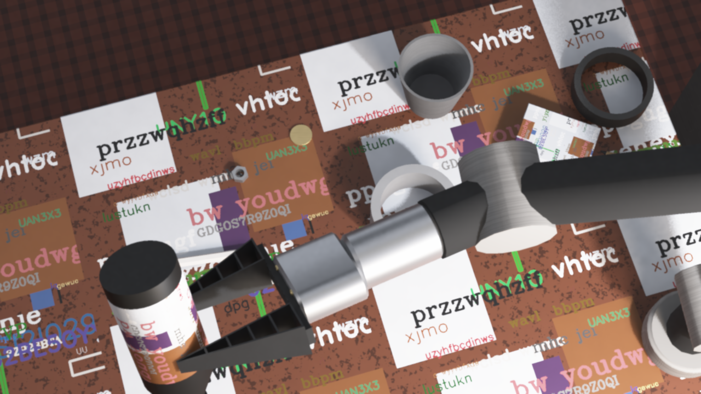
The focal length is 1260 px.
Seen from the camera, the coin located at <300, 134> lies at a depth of 143.8 centimeters.
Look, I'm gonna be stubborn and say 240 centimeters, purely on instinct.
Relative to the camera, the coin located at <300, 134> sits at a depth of 143.8 centimeters.
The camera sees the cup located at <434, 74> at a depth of 146.1 centimeters.
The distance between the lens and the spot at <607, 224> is 140.6 centimeters.
